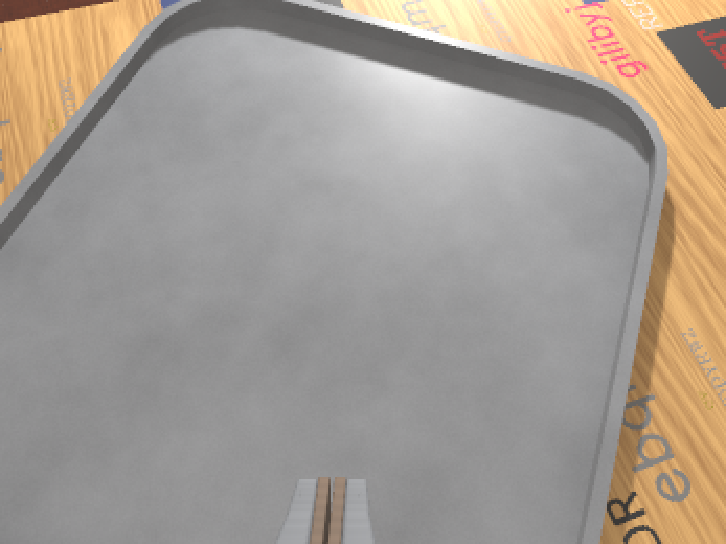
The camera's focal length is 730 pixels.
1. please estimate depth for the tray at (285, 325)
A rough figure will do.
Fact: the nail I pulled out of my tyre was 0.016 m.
0.28 m
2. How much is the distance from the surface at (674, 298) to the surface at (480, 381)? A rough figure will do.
0.09 m
